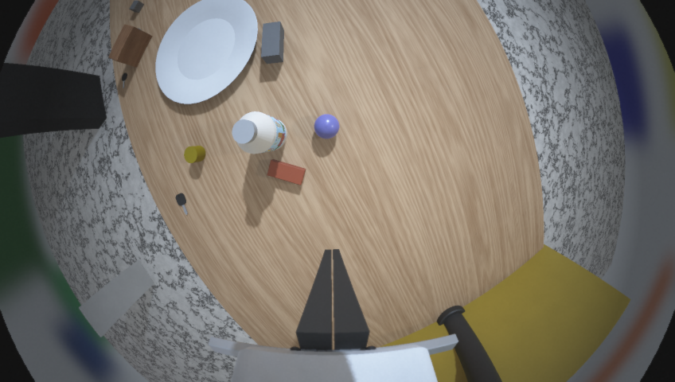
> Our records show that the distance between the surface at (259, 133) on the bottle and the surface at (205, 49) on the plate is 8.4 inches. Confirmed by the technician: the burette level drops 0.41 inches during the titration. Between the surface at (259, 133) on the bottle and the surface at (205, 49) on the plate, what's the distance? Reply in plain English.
It comes to 8.4 inches.
